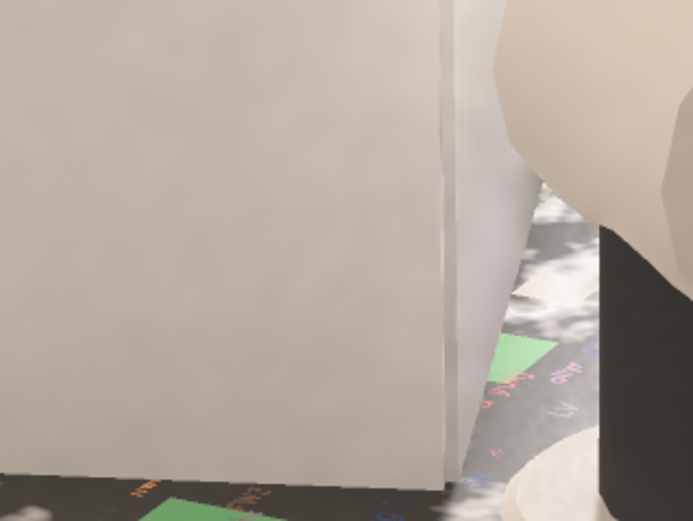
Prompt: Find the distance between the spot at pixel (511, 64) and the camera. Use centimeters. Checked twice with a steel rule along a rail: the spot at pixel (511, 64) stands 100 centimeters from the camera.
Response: 100 centimeters

